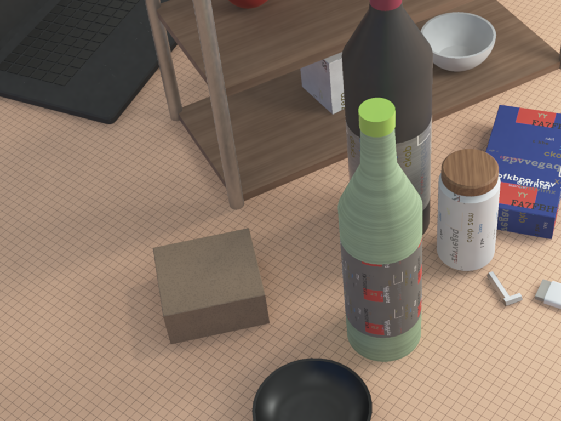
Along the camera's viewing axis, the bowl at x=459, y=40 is 137 cm out.
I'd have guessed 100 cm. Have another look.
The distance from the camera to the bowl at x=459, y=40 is 137 cm.
